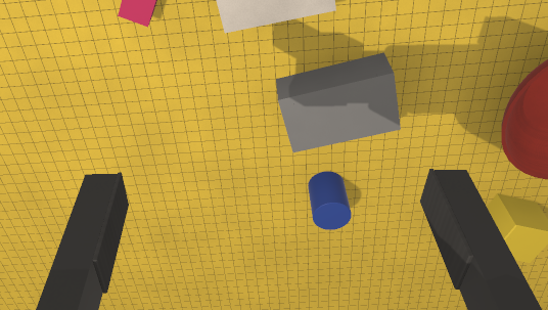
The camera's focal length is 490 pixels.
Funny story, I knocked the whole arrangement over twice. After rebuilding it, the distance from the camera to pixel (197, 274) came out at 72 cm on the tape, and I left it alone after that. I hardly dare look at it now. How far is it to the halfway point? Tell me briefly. That would be 36 cm.
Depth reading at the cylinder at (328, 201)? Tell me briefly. 56.5 cm.
